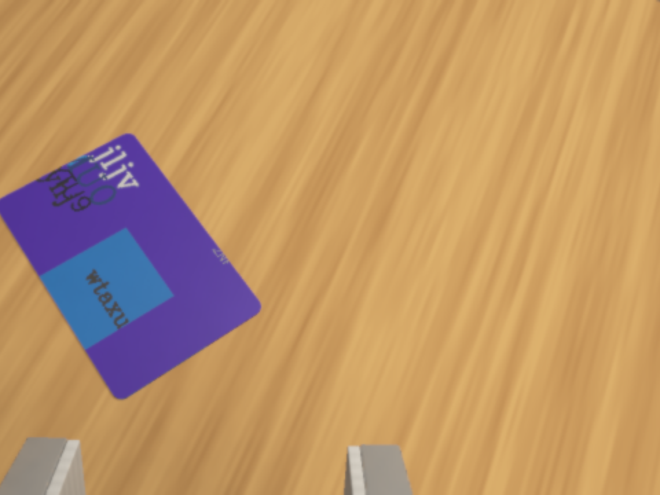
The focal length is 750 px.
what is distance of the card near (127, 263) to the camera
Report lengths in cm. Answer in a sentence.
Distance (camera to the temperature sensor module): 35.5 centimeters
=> The depth of the card near (127, 263) is 24.7 centimeters.
